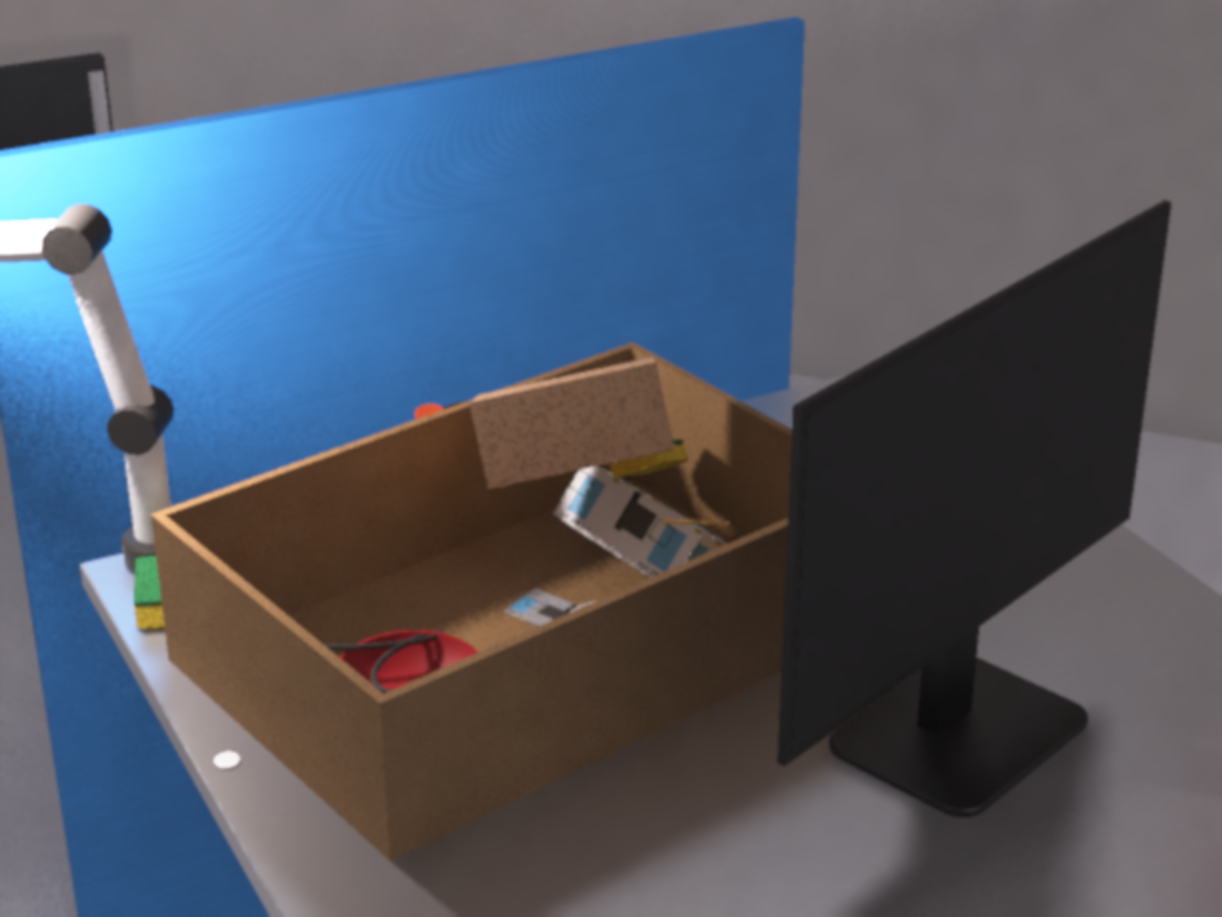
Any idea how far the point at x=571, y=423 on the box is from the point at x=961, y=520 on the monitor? Approximately 0.41 m.
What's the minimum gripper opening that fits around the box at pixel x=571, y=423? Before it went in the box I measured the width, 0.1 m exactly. Using the given value, 0.1 m.
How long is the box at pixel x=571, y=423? 0.2 m.
